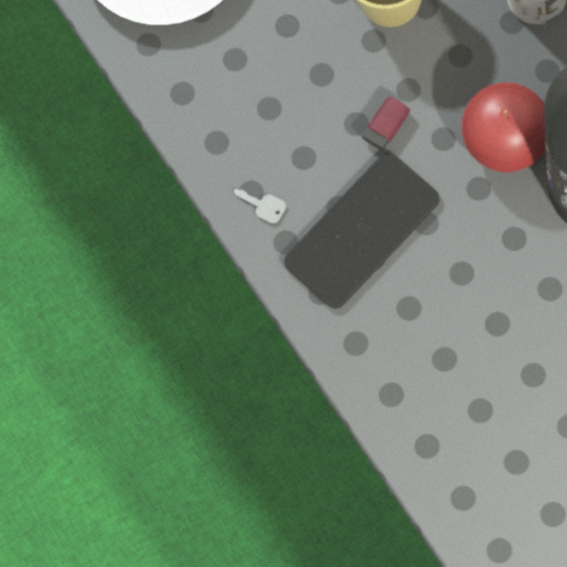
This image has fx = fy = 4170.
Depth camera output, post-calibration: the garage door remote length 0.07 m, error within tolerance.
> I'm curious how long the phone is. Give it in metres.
0.14
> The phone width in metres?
0.07
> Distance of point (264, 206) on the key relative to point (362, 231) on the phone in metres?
0.09
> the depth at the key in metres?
3.7
